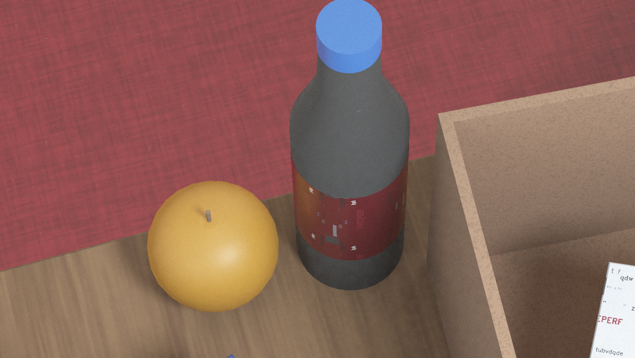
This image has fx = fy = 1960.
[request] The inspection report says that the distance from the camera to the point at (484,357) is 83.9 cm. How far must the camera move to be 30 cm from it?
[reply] 53.9 cm
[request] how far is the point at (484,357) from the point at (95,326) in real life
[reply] 21.9 cm
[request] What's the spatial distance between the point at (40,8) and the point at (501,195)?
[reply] 111.4 cm
